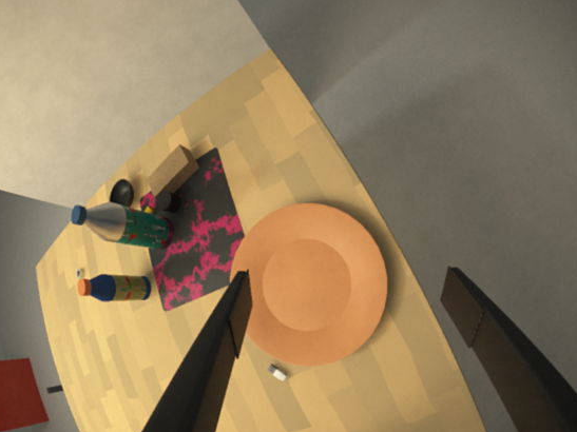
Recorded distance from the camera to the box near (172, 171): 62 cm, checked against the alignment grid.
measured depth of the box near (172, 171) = 62 cm
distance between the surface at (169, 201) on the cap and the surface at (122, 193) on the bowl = 23 cm
